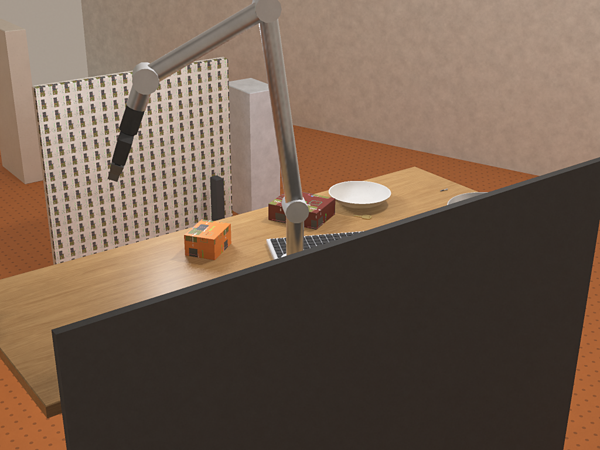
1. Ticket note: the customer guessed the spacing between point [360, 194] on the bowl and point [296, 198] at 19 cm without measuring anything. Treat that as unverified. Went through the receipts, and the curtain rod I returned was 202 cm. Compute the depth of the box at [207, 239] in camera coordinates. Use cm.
221 cm
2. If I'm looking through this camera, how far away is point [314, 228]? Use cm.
241 cm
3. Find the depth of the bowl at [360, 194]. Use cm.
264 cm
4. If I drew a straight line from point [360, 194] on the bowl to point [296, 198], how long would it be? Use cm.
60 cm
